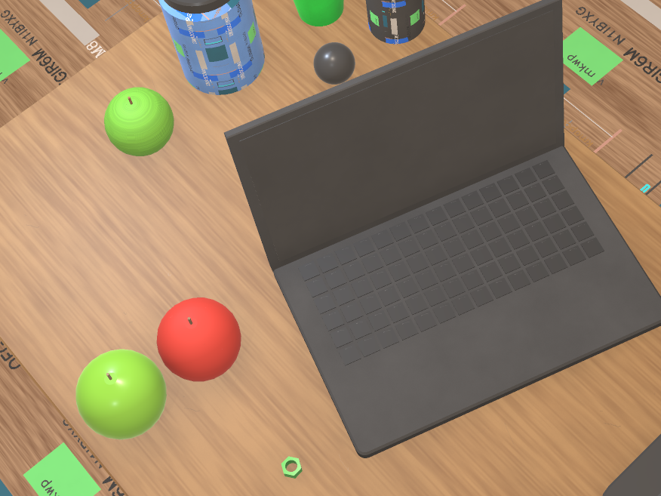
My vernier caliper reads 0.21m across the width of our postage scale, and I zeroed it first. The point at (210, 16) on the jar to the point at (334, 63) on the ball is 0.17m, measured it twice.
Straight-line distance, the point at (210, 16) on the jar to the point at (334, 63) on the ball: 0.17m.
